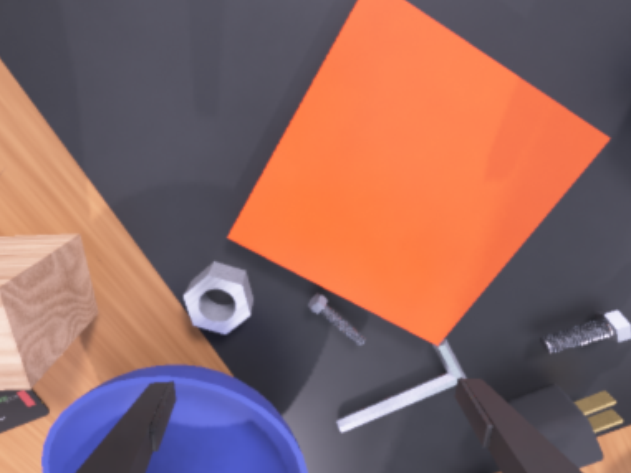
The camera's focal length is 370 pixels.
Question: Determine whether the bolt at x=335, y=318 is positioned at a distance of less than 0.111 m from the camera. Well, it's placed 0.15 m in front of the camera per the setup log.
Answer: No

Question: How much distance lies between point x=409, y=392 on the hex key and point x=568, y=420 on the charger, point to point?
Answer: 0.059 m

